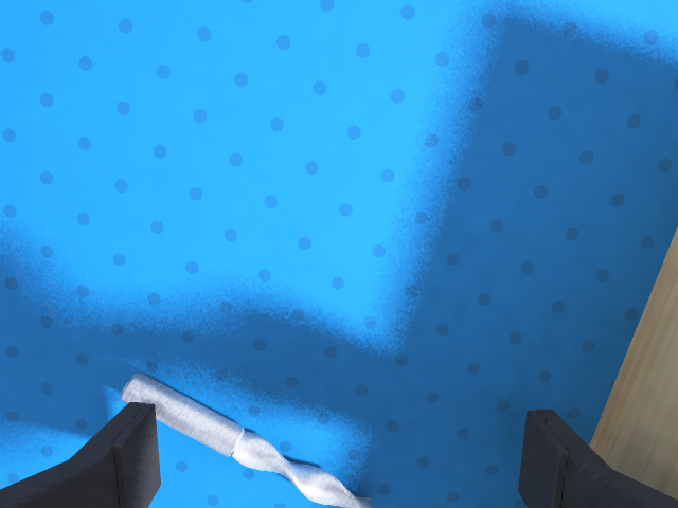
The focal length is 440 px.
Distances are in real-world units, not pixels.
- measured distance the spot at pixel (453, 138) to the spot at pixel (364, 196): 1 in
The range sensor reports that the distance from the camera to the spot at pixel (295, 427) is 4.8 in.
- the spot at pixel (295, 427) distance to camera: 4.8 in
